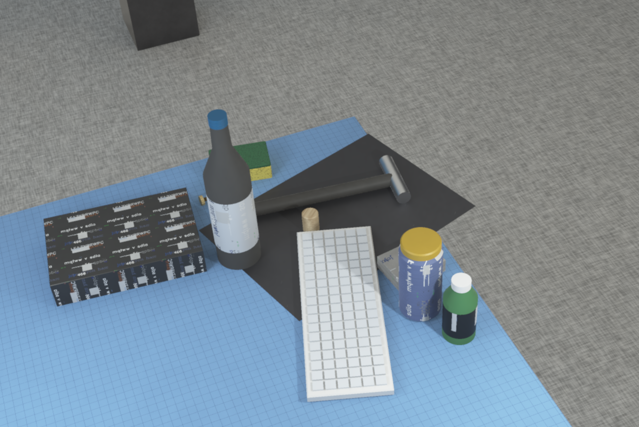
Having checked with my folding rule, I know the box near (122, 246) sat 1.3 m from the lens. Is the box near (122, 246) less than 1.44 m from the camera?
Yes
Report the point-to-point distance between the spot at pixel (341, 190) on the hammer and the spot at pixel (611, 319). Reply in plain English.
Straight line: 0.79 m.
